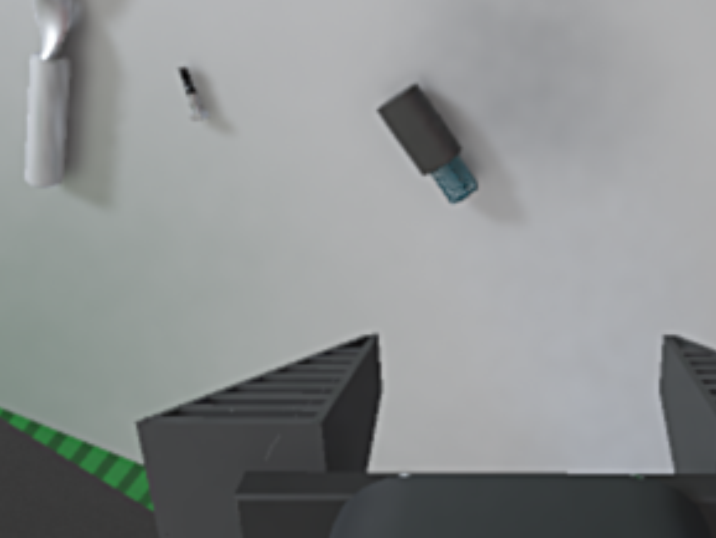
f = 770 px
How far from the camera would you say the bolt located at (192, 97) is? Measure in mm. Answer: 289 mm.
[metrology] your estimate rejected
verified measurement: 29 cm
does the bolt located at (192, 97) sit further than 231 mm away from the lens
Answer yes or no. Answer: Yes.
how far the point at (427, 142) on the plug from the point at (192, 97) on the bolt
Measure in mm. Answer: 88 mm.
